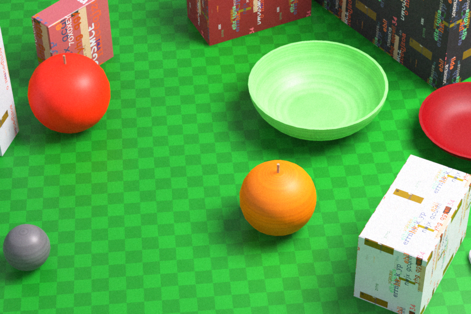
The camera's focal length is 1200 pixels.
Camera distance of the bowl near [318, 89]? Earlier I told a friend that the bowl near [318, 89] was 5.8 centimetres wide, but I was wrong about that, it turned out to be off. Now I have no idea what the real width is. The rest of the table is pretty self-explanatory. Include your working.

Physical size ~ 14.1 cm
Edges: (249, 90), (388, 90)
Size in pixels = 388 - 249 = 139 px
Depth = focal length * physical size / size in pixels = 1200 * 14.1 / 139 = 121.7 cm
